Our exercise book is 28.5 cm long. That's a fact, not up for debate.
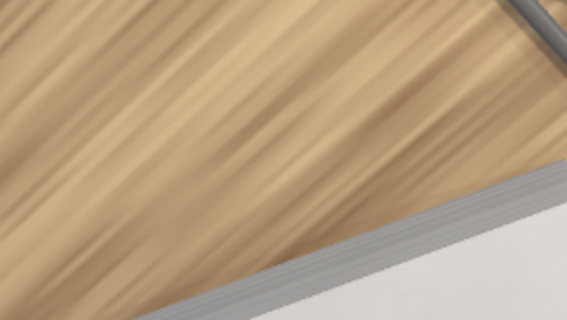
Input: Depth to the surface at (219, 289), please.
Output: ~20.2 cm.
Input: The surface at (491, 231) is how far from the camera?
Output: ~17 cm.
